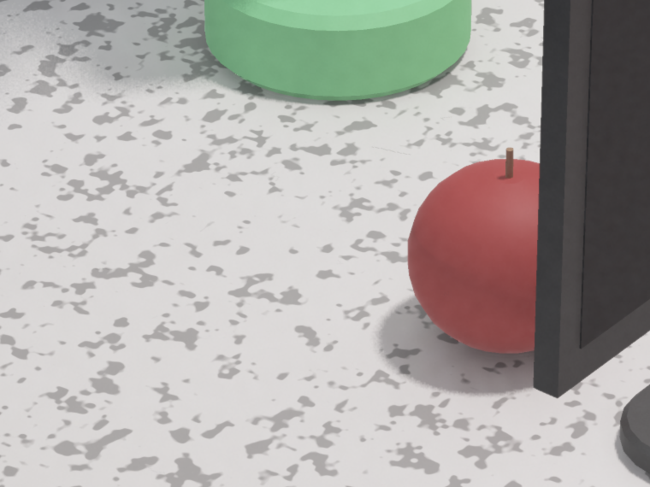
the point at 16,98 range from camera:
143.3 cm.
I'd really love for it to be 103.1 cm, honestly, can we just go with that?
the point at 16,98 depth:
143.3 cm.
